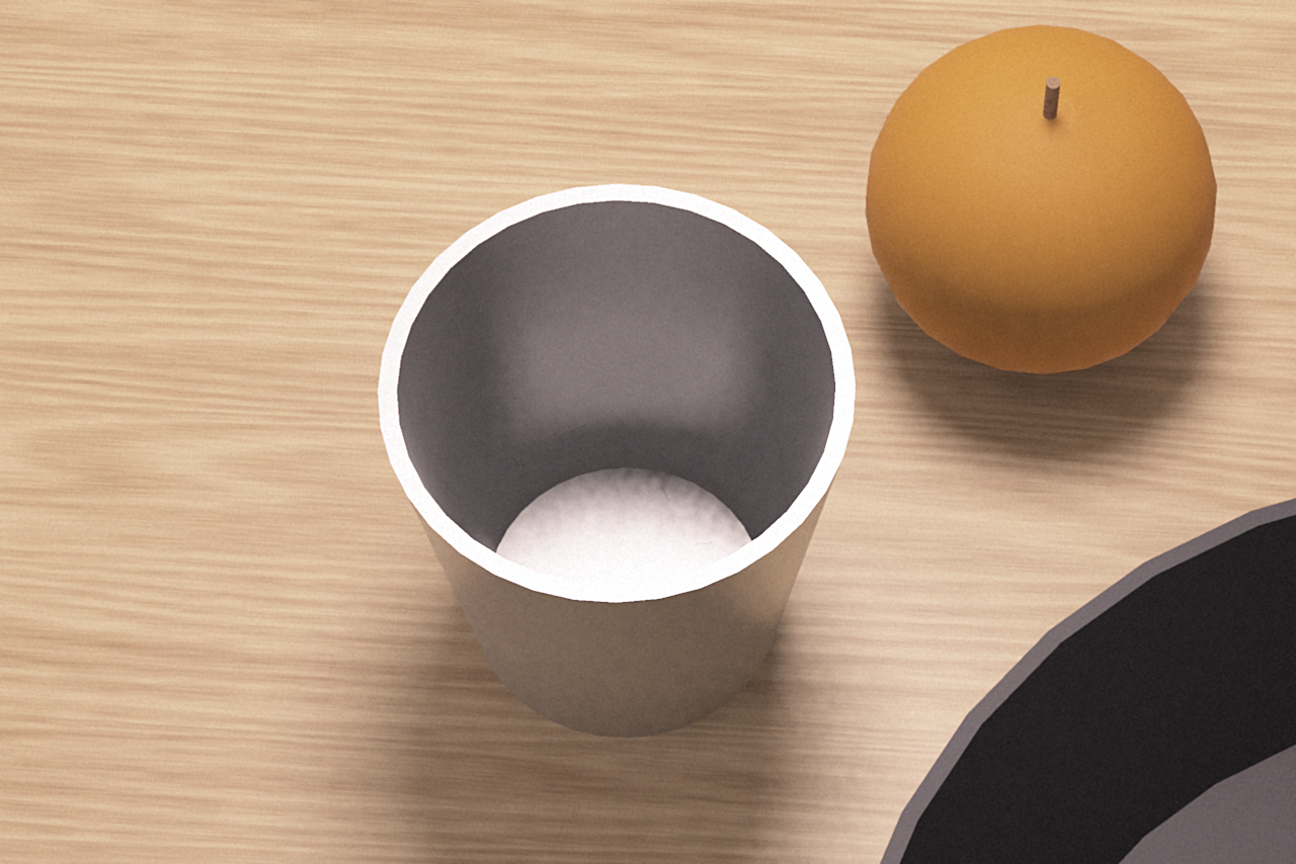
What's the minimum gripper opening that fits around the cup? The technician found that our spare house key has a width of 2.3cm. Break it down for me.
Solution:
Depth ≈ 77.0 cm
Opposite edges: (433, 547), (848, 344)
Apparent size = sqrt((848 - 433)^2 + (547 - 344)^2) = 462 px
Focal length ≈ 4690 px
Actual size = depth * apparent size / focal length = 77.0 * 462 / 4690 = 7.6 cm
